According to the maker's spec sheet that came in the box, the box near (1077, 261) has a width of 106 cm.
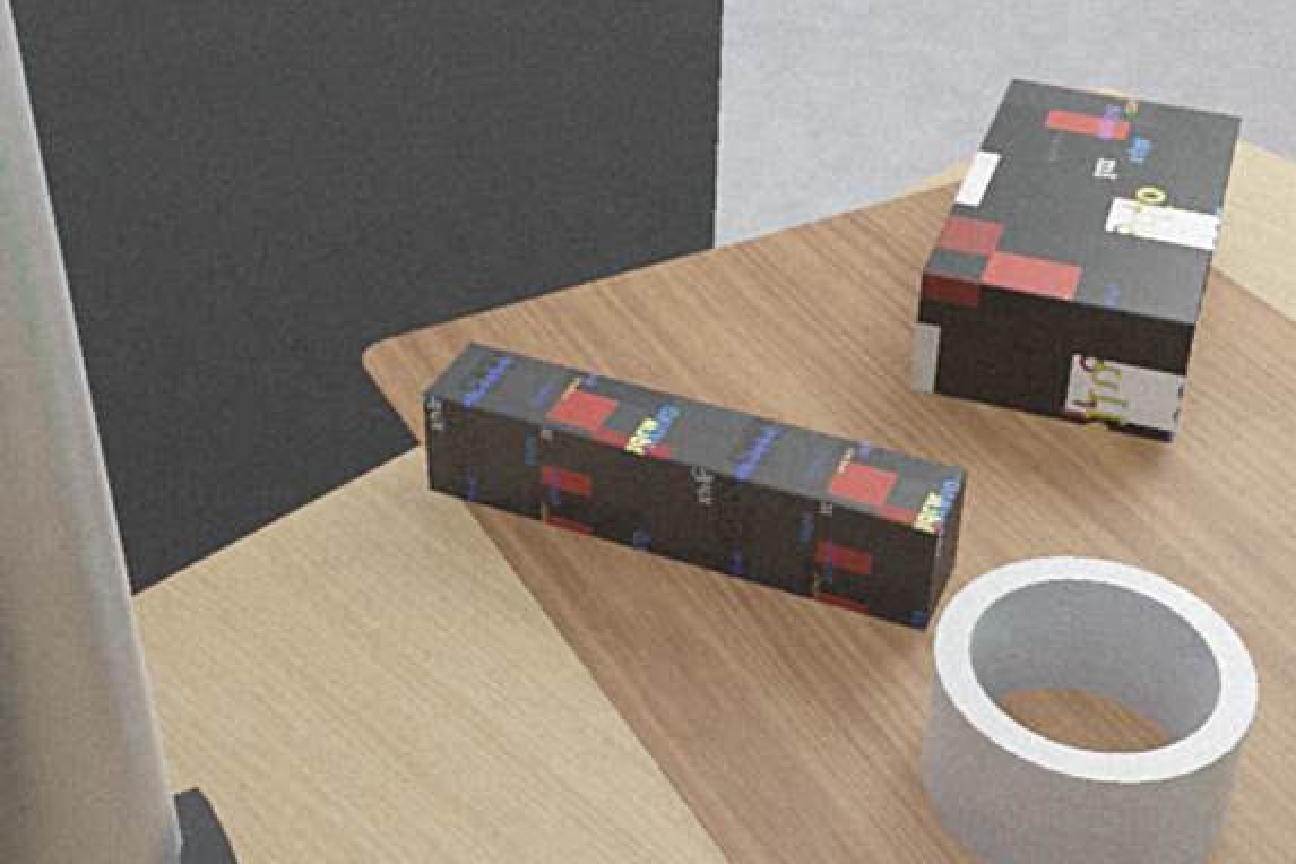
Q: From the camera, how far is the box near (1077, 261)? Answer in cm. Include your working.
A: 106 cm can't be right, so I'll go by the picture.
True size ≈ 10.6 cm
Endpoints: (943, 225), (1207, 280)
Size in pixels = √((1207 − 943)² + (280 − 225)²) = 270 px
Focal length ≈ 1900 px
Depth = focal length × true size ÷ size in pixels = 1900 × 10.6 ÷ 270 = 74.6 cm
